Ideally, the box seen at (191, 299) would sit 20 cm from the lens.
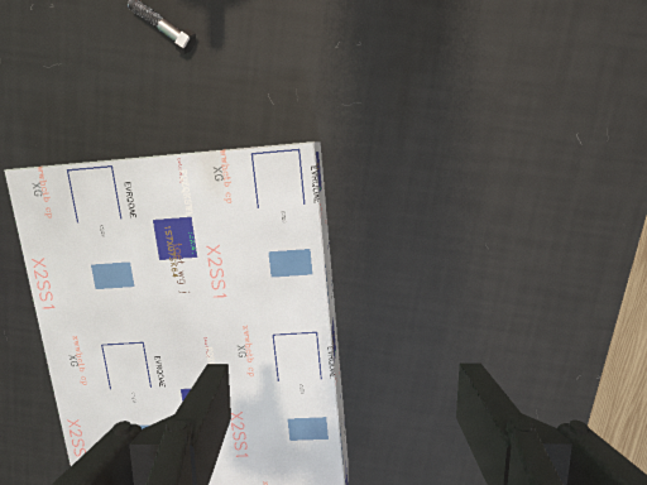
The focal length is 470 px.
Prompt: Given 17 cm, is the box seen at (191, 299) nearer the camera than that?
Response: No.

